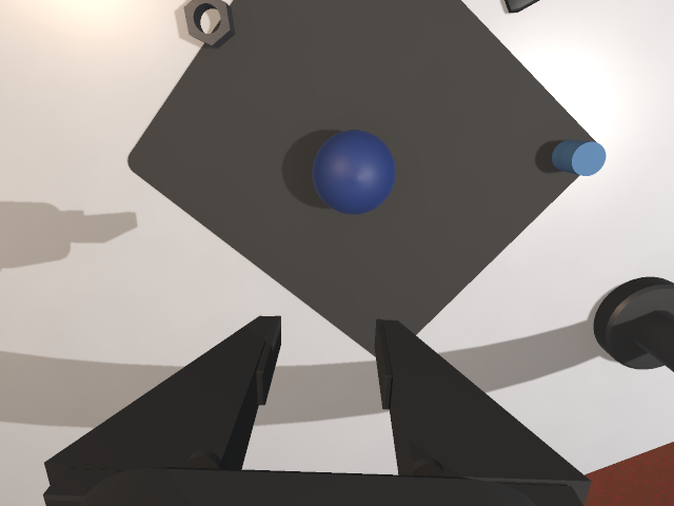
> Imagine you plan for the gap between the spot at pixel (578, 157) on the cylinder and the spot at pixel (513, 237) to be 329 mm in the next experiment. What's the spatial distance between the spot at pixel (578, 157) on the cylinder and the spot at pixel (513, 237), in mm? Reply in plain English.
The 3D distance between the spot at pixel (578, 157) on the cylinder and the spot at pixel (513, 237) comes to 87 mm.
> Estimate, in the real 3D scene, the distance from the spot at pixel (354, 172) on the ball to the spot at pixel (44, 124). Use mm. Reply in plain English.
The straight-line distance between the spot at pixel (354, 172) on the ball and the spot at pixel (44, 124) is 275 mm.
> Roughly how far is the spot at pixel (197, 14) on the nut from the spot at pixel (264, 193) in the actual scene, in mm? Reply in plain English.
Measured point to point, the spot at pixel (197, 14) on the nut and the spot at pixel (264, 193) are 147 mm apart.
